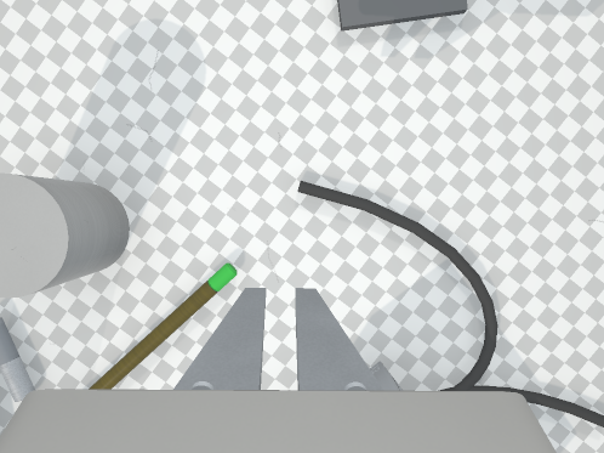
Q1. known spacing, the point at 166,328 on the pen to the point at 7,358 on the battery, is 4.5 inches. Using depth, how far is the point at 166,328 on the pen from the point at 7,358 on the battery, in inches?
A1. 4.5

